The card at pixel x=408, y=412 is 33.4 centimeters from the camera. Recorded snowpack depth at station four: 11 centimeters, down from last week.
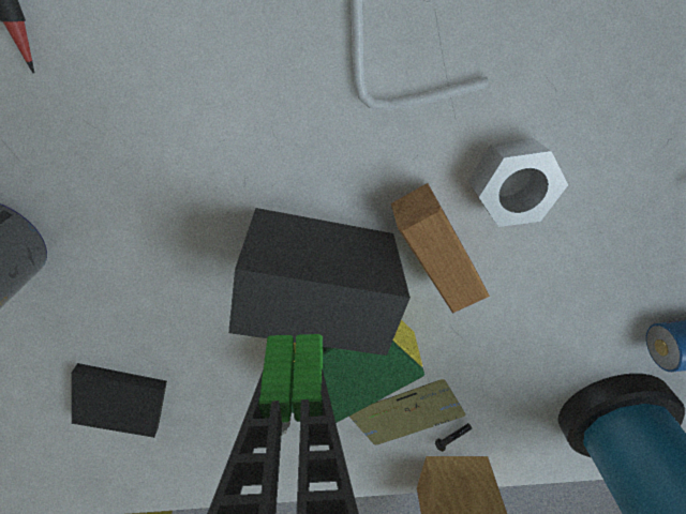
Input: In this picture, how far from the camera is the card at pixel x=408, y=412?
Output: 33.4 centimeters
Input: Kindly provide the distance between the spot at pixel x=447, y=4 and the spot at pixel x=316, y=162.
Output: 9.2 centimeters
